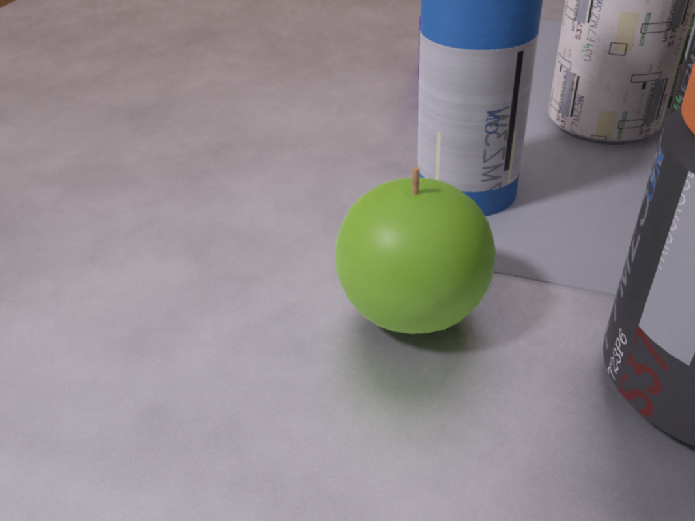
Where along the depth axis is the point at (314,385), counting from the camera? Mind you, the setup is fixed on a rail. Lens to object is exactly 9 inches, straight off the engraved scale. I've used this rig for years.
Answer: 9 inches
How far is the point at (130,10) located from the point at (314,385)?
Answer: ~19.5 inches
